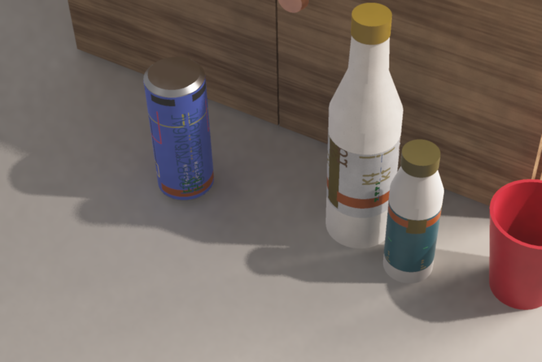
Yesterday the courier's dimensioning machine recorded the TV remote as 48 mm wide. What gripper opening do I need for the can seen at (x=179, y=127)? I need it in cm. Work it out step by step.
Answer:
Distance from the camera ≈ 88.4 cm
Opposite edges: (150, 132), (209, 124)
Apparent span = √((209 − 150)² + (132 − 124)²) = 60 px
Focal length ≈ 1000 px
Physical span = distance from the camera × apparent span / focal length = 88.4 × 60 / 1000 = 5.3 cm
